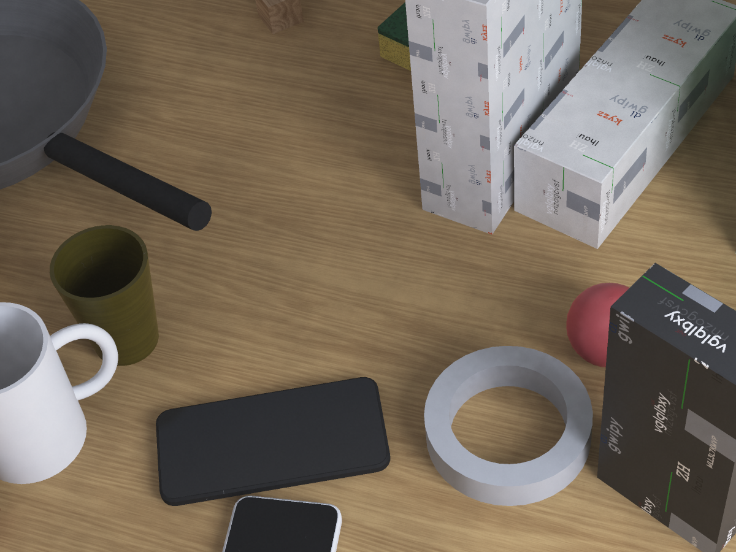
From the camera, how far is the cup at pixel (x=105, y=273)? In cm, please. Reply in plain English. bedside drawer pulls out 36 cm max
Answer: Relative to the camera, the cup at pixel (x=105, y=273) sits at a depth of 97.9 cm.
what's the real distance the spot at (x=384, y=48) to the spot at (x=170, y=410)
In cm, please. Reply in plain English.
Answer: Measured point to point, the spot at (x=384, y=48) and the spot at (x=170, y=410) are 37.4 cm apart.
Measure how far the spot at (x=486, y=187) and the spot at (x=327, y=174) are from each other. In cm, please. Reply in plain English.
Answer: As the crow flies, the spot at (x=486, y=187) to the spot at (x=327, y=174) is 14.8 cm.
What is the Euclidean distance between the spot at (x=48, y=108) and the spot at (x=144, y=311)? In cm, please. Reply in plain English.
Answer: As the crow flies, the spot at (x=48, y=108) to the spot at (x=144, y=311) is 28.3 cm.
